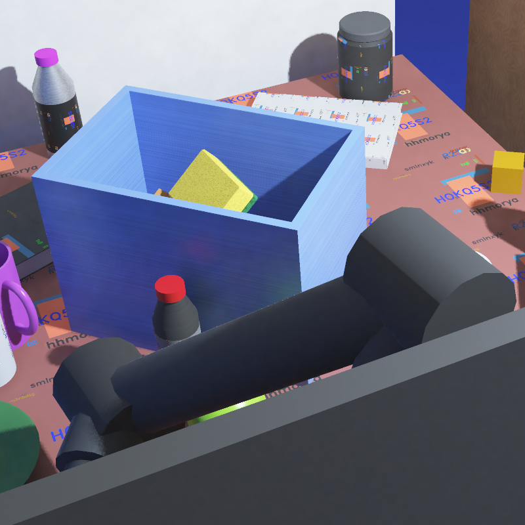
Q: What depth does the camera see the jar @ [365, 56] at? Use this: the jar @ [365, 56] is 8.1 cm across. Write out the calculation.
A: True size = 8.1 cm, as given
Edges: (338, 56), (392, 56)
Size in the image = 392 - 338 = 54 px
Focal length ≈ 1070 px
Distance from the camera = focal length * true size / size in the image = 1070 * 8.1 / 54 = 160.5 cm
